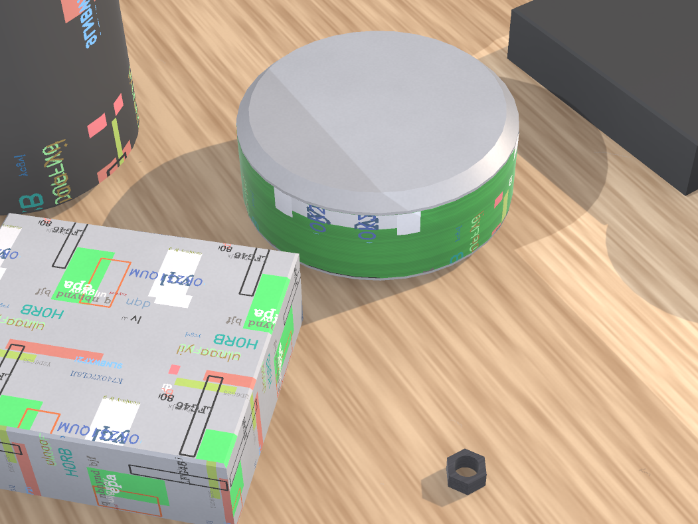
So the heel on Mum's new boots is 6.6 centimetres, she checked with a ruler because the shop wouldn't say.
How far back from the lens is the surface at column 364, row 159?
35.9 centimetres
